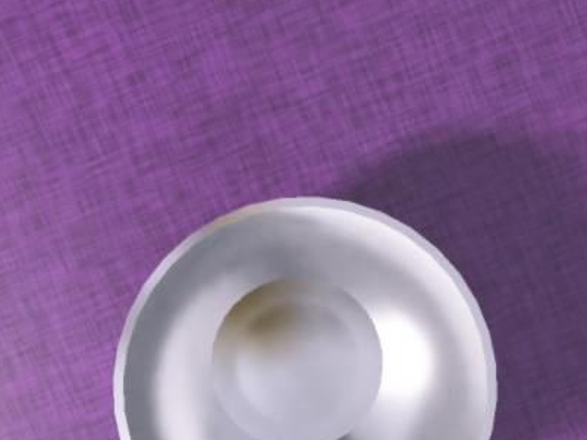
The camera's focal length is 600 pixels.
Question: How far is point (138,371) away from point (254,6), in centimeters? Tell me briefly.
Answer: Somewhere around 14 centimeters.

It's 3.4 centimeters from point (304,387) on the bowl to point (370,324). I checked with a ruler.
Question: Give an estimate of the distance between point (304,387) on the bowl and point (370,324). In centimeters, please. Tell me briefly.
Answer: It comes to 3.4 centimeters.

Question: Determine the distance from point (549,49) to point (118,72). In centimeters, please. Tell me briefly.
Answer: Straight line: 16.2 centimeters.

